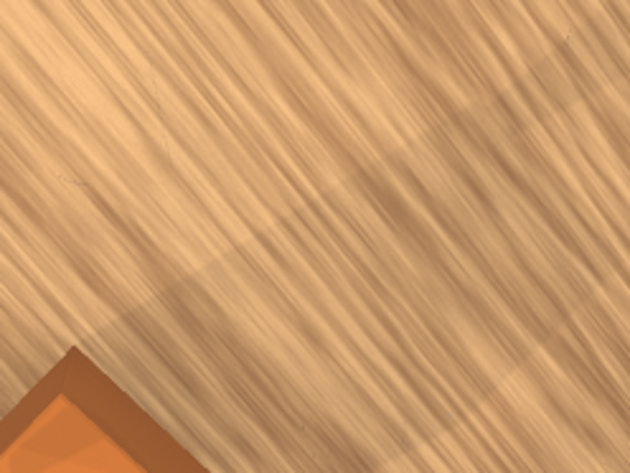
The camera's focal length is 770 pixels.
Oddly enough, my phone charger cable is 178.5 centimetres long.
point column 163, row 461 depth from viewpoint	15.2 centimetres
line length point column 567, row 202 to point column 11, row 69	13.9 centimetres
